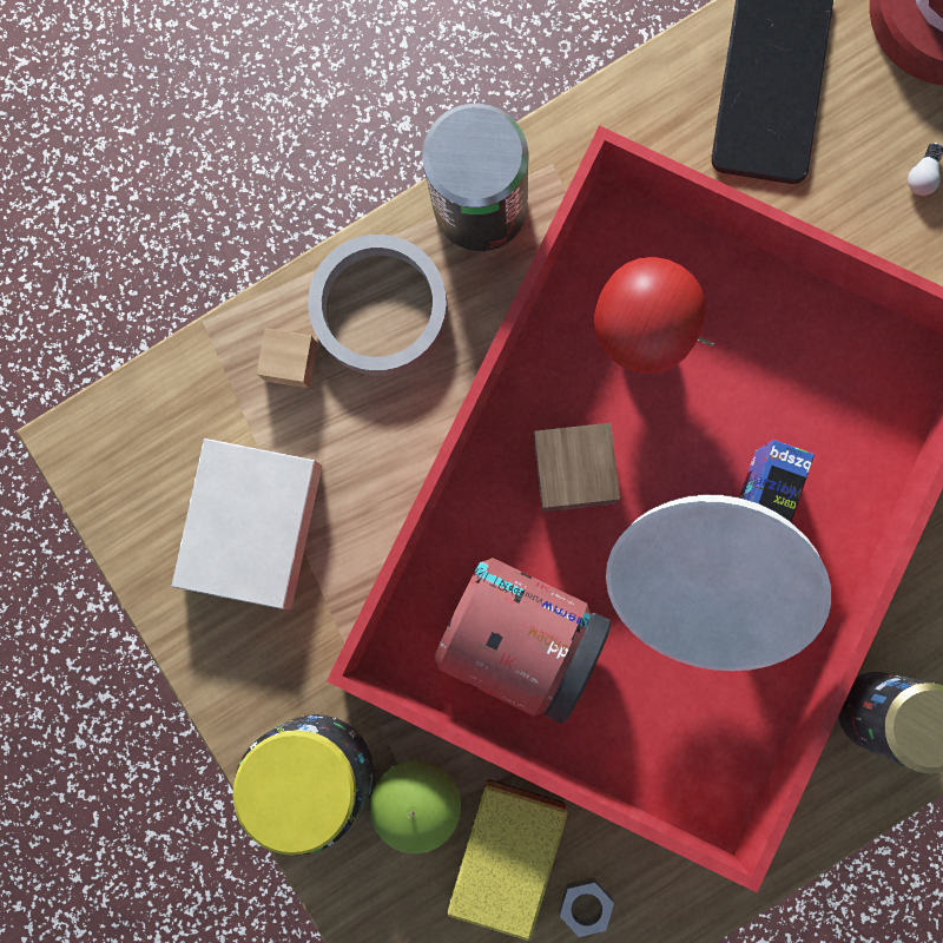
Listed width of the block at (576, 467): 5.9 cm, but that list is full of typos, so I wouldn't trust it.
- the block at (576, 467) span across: 5 cm
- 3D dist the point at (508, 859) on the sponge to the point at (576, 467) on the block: 25.9 cm
